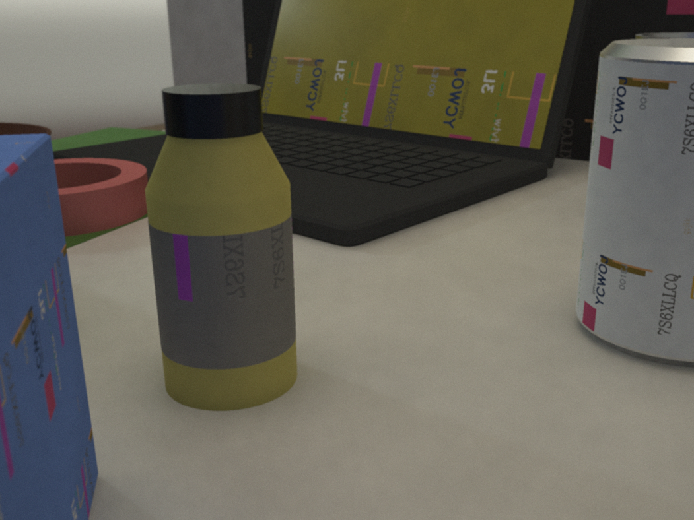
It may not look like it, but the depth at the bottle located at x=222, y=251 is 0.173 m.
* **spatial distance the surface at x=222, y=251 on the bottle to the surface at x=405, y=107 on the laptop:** 0.329 m
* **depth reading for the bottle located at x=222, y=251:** 0.173 m
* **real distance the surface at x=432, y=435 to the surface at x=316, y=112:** 0.387 m
